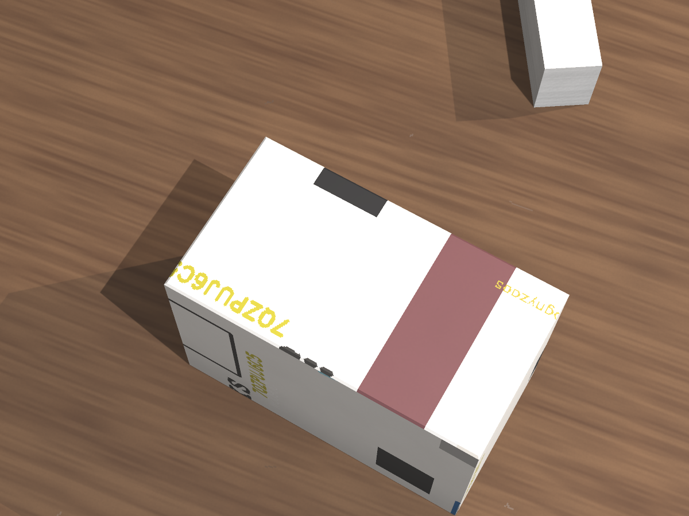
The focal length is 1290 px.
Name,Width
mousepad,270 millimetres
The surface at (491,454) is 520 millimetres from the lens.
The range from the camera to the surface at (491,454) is 520 millimetres.
